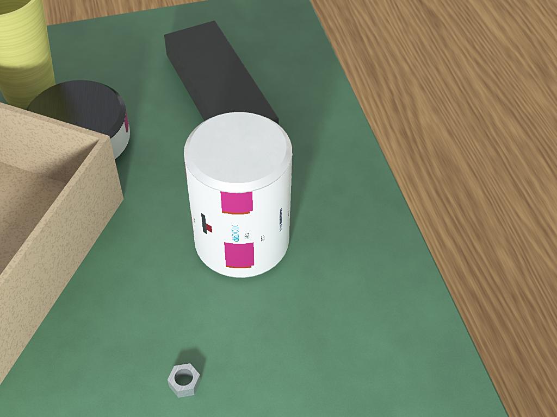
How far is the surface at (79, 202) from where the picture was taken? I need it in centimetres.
57.8 centimeters
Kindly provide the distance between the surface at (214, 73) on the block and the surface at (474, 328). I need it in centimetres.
90.5 centimeters
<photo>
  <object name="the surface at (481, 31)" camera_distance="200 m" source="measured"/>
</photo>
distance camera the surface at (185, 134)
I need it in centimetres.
69.7 centimeters
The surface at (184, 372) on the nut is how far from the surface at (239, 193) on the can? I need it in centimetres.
13.3 centimeters
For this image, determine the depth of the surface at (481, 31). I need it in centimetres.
200 m can't be right. It looks like about 195.7 centimeters.
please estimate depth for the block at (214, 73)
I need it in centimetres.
70.7 centimeters
